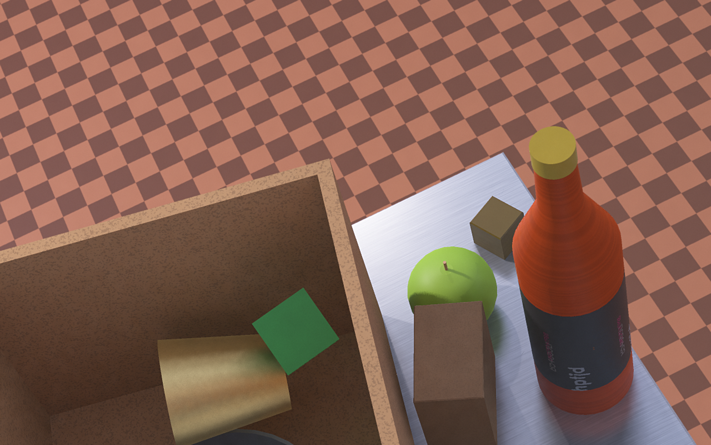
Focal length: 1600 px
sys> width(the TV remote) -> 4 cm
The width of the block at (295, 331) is 5 cm.
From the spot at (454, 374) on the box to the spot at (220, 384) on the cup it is 17 cm.
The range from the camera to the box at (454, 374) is 119 cm.
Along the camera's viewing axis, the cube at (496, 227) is 132 cm out.
